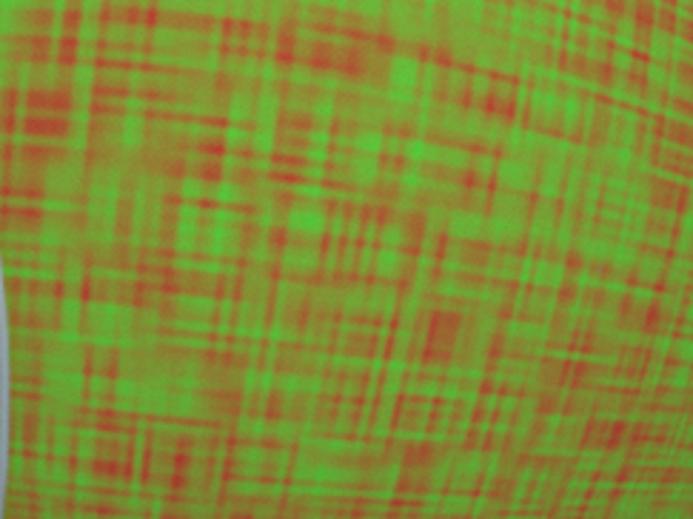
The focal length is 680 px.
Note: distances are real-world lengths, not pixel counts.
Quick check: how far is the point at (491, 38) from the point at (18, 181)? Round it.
It's about 13 centimetres.
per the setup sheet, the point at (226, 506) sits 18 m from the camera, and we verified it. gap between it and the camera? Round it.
Roughly 18 centimetres. The 18 m figure must have the wrong number or unit.
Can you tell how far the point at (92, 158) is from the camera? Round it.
Roughly 15 centimetres.
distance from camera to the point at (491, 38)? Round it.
About 17 centimetres.
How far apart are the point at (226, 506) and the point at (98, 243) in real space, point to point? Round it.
Roughly 8 centimetres.
